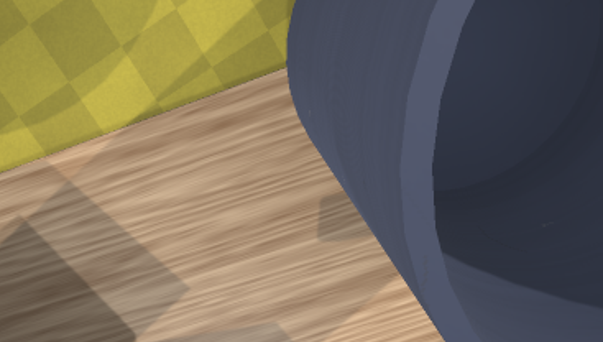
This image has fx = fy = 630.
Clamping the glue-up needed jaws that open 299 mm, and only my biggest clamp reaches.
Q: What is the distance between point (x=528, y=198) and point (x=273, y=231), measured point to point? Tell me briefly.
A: Roughly 64 mm.
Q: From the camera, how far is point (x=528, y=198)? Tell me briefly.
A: Point (x=528, y=198) sits about 157 mm away.
